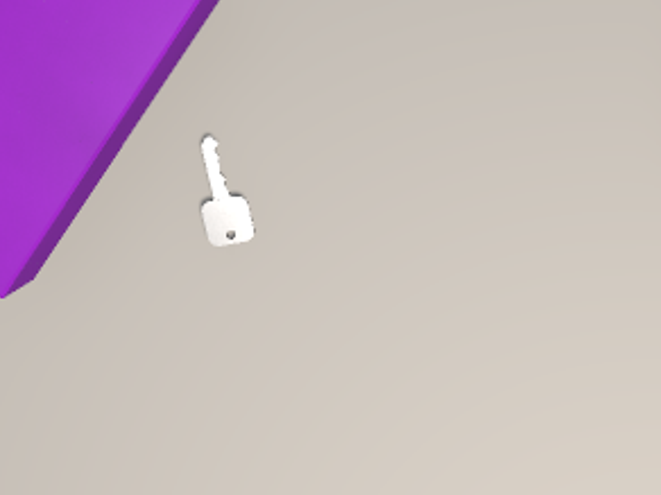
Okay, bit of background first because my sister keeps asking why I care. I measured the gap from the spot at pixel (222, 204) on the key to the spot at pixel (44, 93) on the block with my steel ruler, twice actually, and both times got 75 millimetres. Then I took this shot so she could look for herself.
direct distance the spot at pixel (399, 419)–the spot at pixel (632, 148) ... 146 millimetres.
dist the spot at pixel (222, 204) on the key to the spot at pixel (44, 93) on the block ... 75 millimetres.
